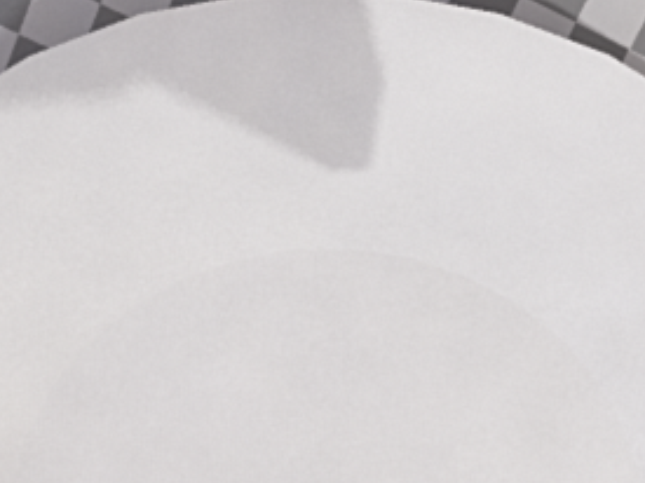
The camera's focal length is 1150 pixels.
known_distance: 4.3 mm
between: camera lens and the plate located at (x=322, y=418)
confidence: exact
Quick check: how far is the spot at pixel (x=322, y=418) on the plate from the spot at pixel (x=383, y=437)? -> Approx. 13 mm
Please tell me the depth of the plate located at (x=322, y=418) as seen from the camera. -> Roughly 231 mm. The 4.3 mm figure must have the wrong number or unit.
